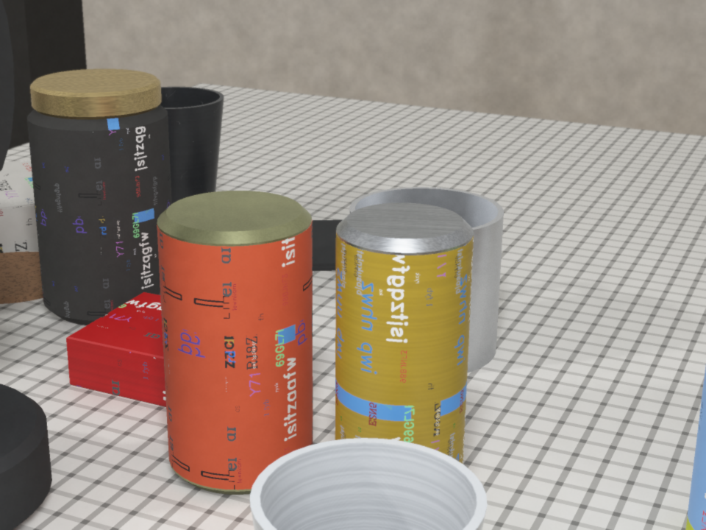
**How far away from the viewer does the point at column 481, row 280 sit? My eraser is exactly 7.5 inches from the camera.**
~24.6 inches

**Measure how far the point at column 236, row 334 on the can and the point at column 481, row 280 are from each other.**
~7.1 inches

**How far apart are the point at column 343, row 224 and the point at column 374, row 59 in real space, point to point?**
~111.4 inches

